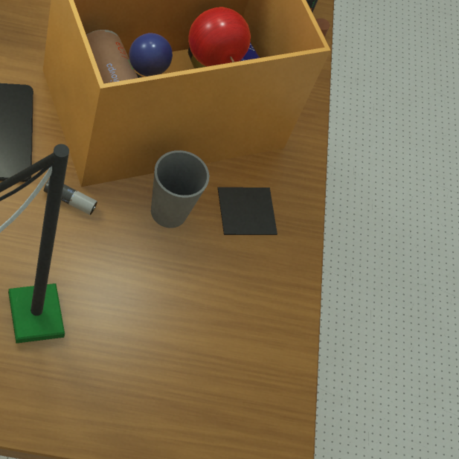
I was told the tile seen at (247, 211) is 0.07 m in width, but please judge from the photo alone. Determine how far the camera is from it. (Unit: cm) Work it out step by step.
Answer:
Physical span ~ 7.2 cm
Edges: (221, 210), (273, 210)
Apparent span = 273 - 221 = 52 px
Focal length ~ 1060 px
Depth = focal length * physical span / apparent span = 1060 * 7.2 / 52 = 146.8 cm
